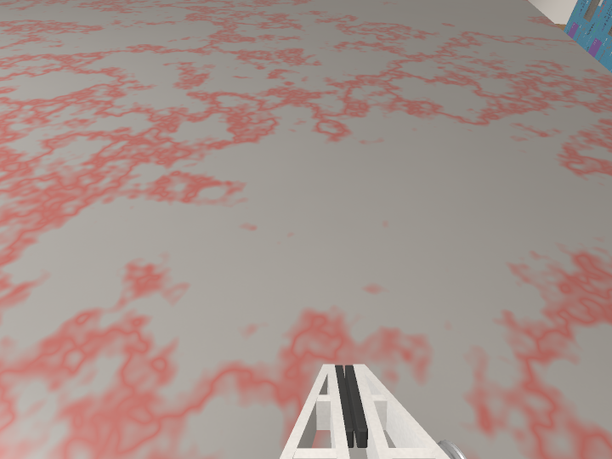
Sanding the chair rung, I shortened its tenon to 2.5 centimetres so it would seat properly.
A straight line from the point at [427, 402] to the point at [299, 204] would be 11.2 centimetres long.
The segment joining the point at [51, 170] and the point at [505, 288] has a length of 25.3 centimetres.
